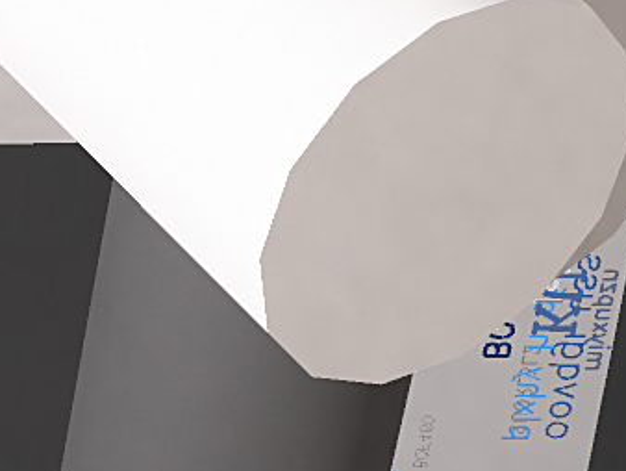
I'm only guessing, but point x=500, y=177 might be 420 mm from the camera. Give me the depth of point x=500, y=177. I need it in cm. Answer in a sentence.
Point x=500, y=177 has a depth from the camera of 72.9 cm.
